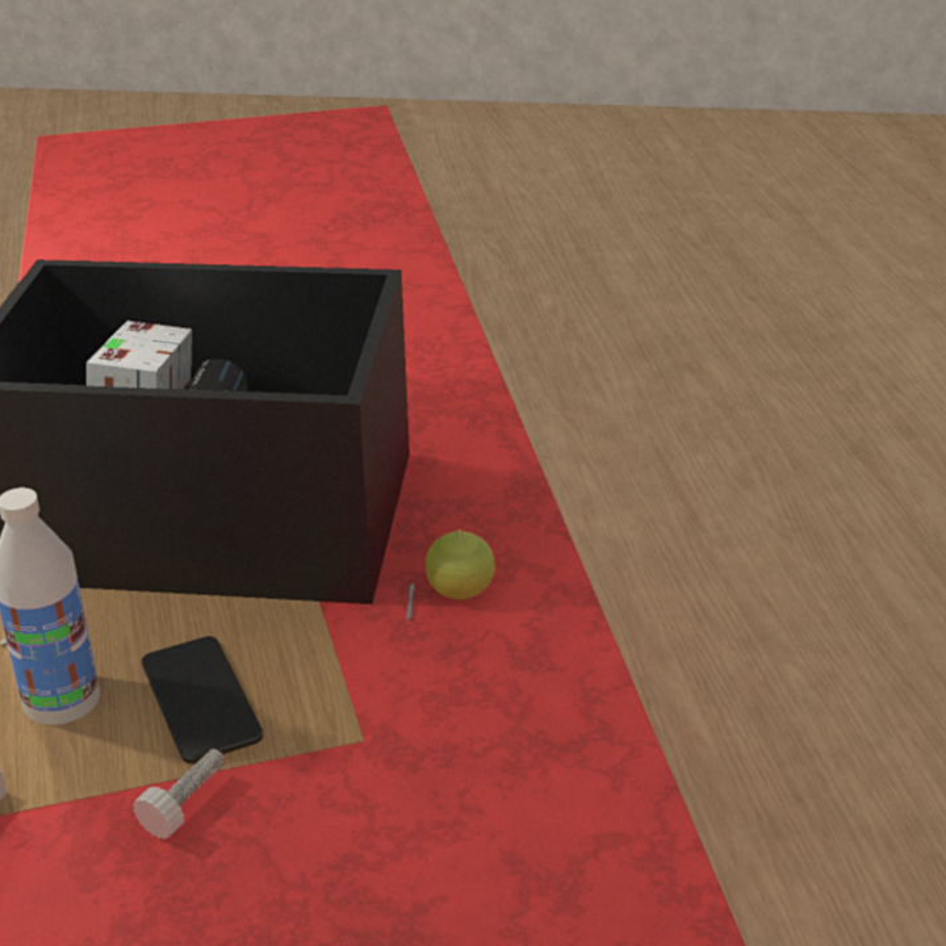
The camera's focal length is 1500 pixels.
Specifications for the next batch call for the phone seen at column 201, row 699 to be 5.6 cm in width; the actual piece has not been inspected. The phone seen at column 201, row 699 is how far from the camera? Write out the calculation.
Real span ≈ 7.1 cm
Edge pixels: (163, 715), (239, 682)
Apparent span = √((239 − 163)² + (715 − 682)²) = 83 px
Distance from the camera = focal length × real span / apparent span = 1500 × 7.1 / 83 = 128.3 cm
